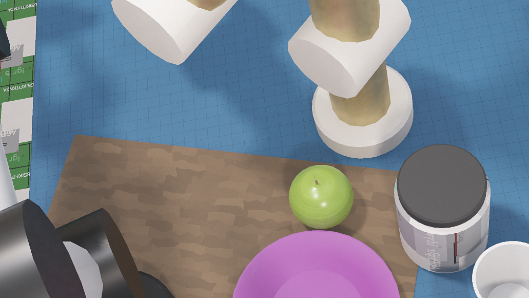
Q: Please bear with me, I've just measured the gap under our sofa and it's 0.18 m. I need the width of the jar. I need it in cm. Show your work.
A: Distance from the camera ≈ 87.2 cm
Edge pixels: (396, 208), (489, 208)
Size in the image = 489 - 396 = 93 px
Focal length ≈ 930 px
True size = distance from the camera × size in the image / focal length = 87.2 × 93 / 930 = 8.7 cm
